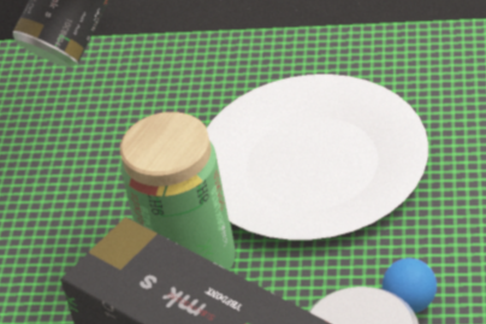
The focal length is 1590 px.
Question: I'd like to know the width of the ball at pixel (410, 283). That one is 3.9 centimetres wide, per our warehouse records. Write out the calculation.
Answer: Actual span = 3.9 cm, as given
So the width is 3.9 cm.
